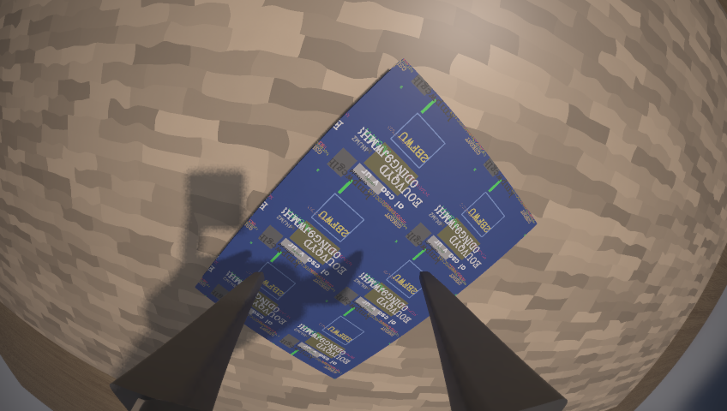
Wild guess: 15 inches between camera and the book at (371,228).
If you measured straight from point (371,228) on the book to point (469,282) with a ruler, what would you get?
That's roughly 3.1 inches.

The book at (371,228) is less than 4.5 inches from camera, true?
No

